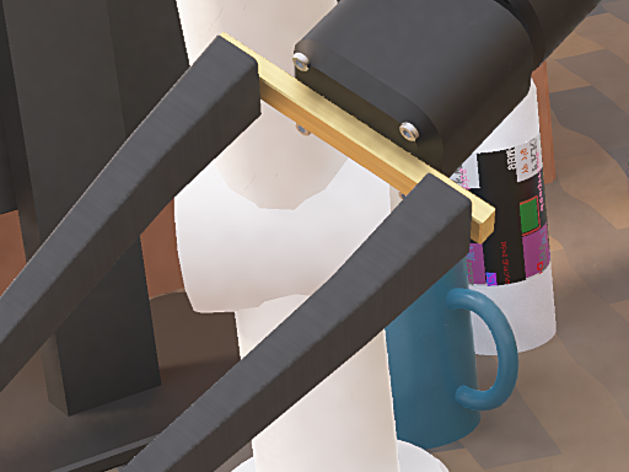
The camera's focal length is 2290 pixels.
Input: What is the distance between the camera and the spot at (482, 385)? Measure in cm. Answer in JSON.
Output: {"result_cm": 119.8}
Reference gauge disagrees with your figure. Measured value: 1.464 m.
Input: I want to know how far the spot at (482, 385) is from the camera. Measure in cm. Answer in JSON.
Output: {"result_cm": 146.4}
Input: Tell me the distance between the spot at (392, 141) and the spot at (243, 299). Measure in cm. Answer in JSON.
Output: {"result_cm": 50.2}
